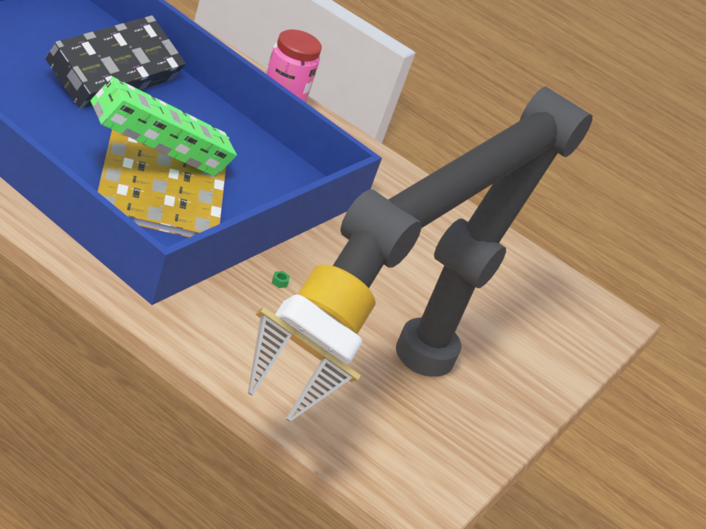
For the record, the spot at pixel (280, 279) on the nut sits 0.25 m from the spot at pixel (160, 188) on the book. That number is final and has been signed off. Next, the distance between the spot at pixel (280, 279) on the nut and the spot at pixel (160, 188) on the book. 0.25 m
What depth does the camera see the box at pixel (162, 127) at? ~2.12 m
